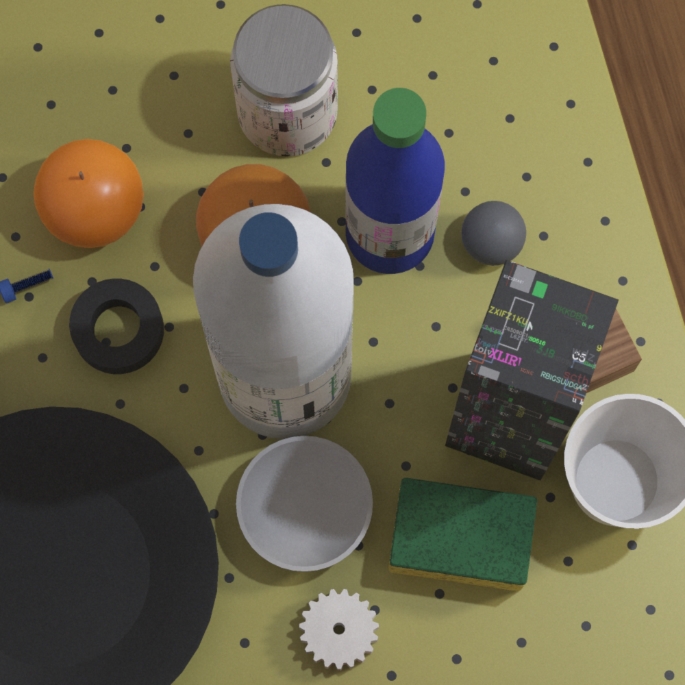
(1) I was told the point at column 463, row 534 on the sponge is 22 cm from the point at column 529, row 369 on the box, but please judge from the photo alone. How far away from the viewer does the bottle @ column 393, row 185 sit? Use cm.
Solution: Roughly 119.7 cm.
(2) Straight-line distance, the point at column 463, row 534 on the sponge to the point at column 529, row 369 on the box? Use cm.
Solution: Roughly 19.8 cm.
